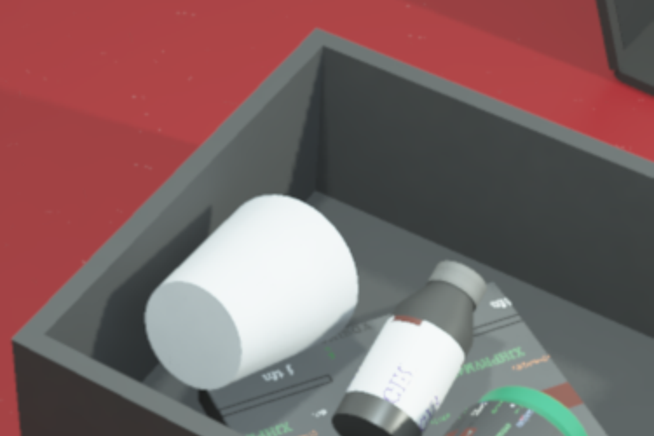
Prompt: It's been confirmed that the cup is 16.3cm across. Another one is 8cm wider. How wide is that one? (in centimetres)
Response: Going by the figure you gave, it's 24.3cm.

